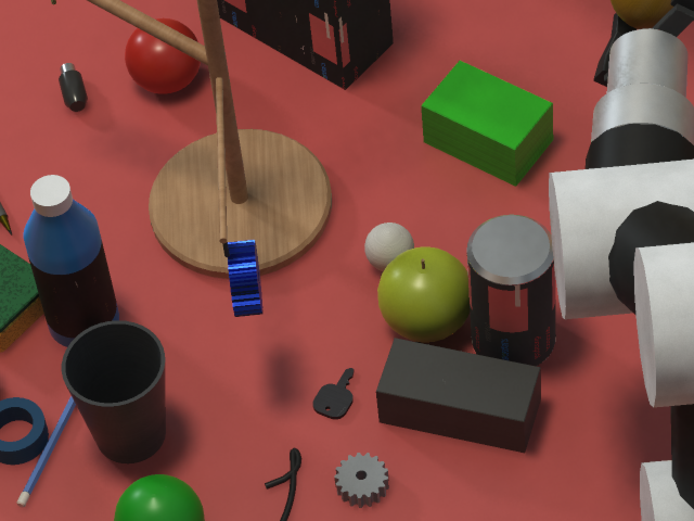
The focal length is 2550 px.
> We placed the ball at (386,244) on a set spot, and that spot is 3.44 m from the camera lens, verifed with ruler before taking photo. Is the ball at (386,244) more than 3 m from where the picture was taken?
Yes
